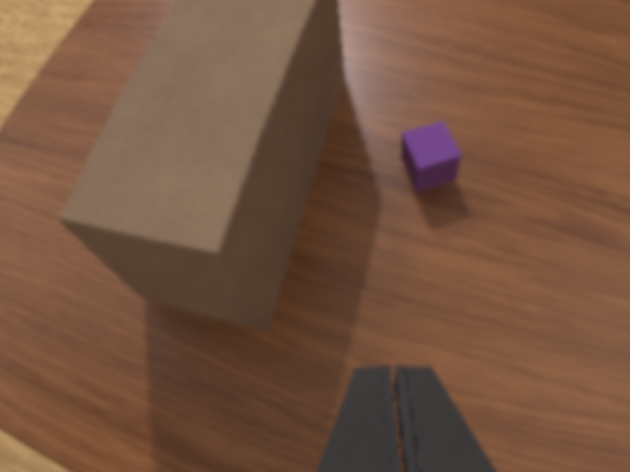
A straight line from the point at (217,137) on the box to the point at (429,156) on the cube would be 100 mm long.
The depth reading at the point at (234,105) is 186 mm.
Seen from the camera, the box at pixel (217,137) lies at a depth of 181 mm.
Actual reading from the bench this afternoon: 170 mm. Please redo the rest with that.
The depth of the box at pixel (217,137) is 170 mm.
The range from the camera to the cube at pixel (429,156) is 224 mm.
